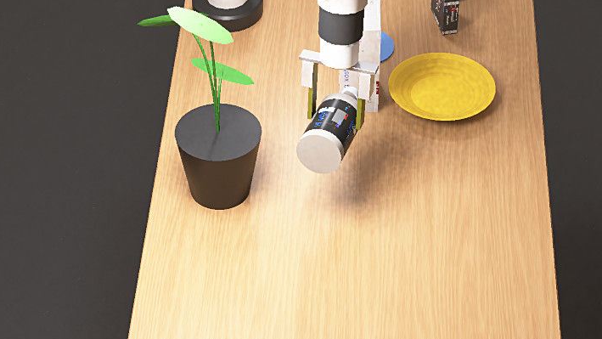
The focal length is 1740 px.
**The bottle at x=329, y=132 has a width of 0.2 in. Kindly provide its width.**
About 0.2 ft, going by the photo. Is 0.2 in a typo?

